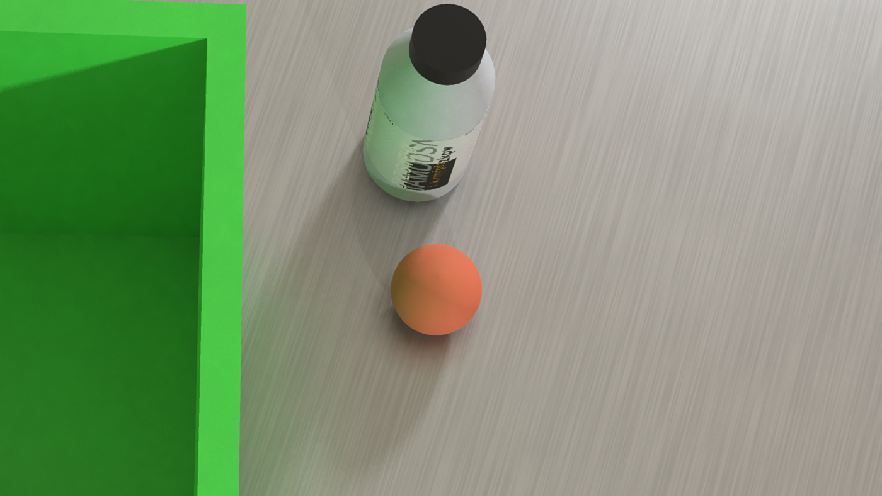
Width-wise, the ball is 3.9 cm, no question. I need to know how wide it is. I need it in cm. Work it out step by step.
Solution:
Real size ≈ 3.9 cm (from the question)
Answer: 3.9 cm
